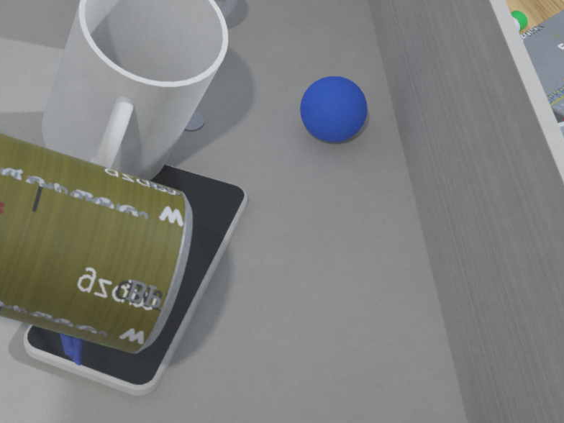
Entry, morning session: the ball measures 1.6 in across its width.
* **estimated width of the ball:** 1.6 in
